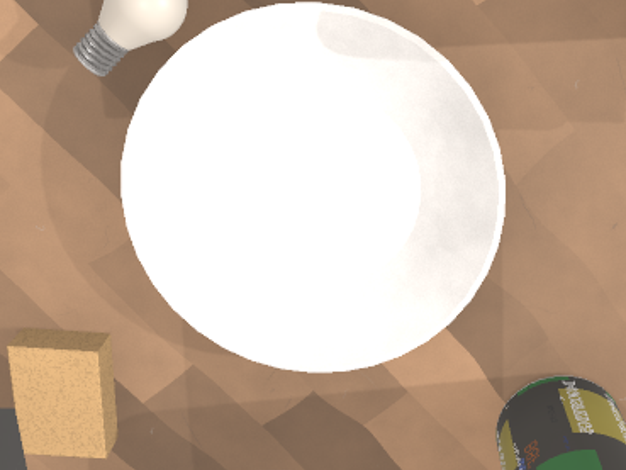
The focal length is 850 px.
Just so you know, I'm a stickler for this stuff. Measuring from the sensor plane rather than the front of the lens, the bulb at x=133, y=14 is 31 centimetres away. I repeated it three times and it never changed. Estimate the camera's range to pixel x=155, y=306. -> 37.9 centimetres
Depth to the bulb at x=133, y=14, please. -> 31 centimetres
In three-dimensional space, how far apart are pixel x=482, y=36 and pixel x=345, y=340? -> 13.4 centimetres
